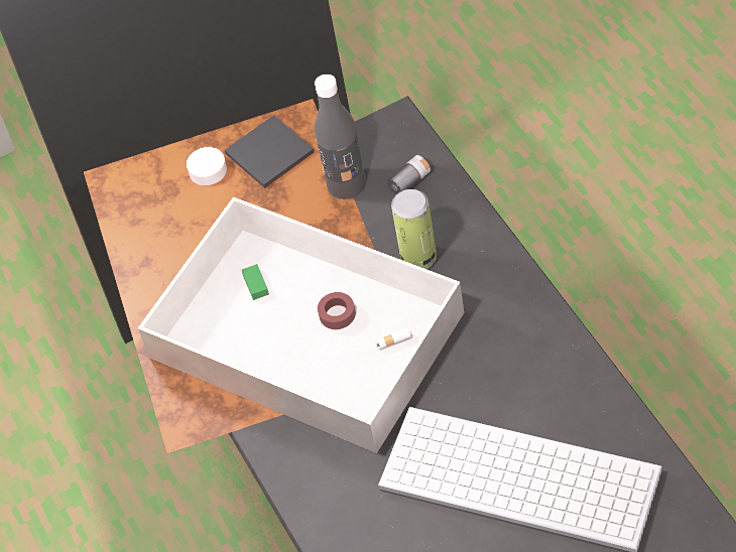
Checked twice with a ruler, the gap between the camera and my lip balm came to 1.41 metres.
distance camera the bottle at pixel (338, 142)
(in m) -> Approximately 2.8 metres
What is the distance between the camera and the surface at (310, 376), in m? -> Approximately 2.72 metres
